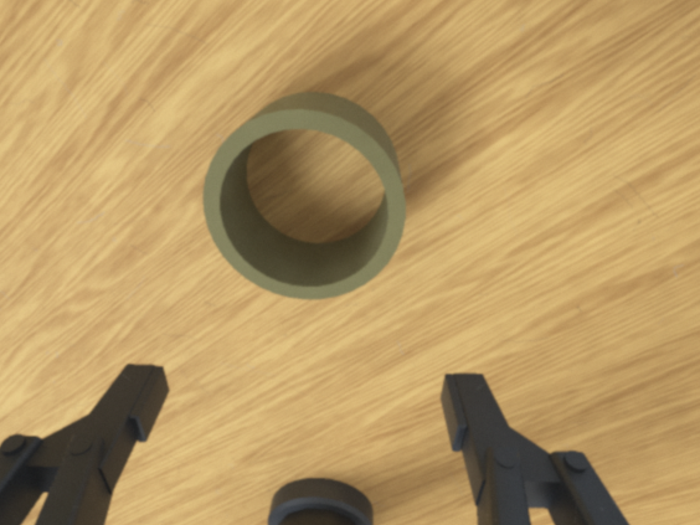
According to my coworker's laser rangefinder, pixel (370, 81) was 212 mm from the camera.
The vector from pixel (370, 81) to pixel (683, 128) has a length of 153 mm.
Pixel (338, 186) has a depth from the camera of 239 mm.
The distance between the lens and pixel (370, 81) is 212 mm.
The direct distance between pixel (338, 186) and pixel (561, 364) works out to 189 mm.
